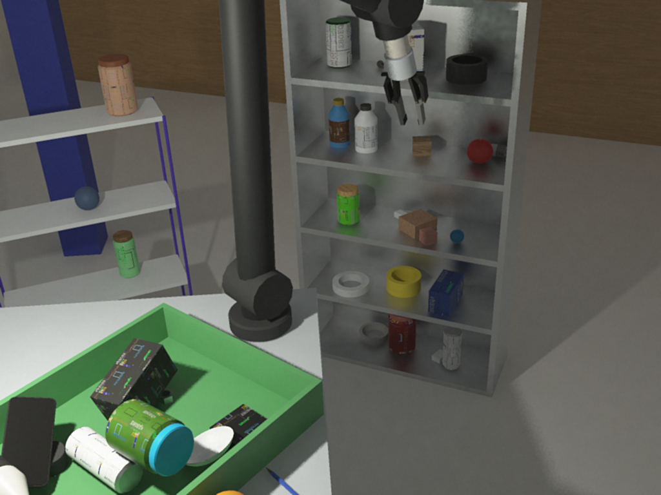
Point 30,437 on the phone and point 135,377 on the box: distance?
approx 7.2in
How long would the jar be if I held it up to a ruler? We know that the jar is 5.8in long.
Using the given value, 5.8in.
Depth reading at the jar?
Depth: 47.7in.
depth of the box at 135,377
The depth is 55in.
